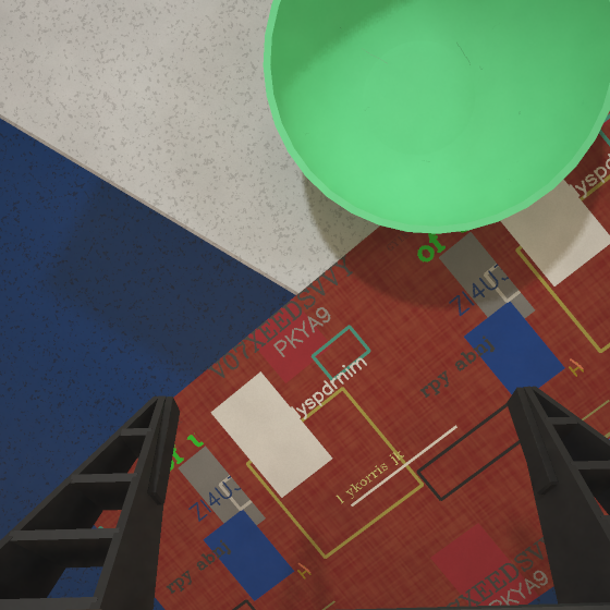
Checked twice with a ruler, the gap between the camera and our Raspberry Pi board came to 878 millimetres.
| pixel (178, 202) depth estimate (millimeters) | 244 |
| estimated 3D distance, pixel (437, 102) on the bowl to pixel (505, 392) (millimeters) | 151 |
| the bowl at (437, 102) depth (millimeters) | 227 |
